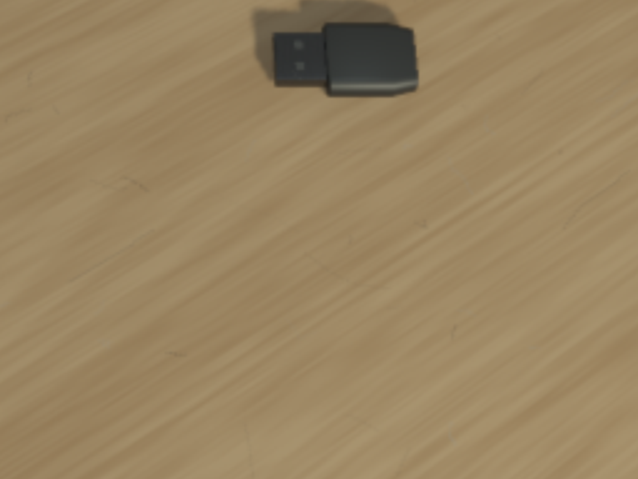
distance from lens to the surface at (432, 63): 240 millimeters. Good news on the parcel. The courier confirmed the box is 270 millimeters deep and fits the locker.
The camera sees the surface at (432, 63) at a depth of 240 millimeters.
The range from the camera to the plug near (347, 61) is 229 millimeters.
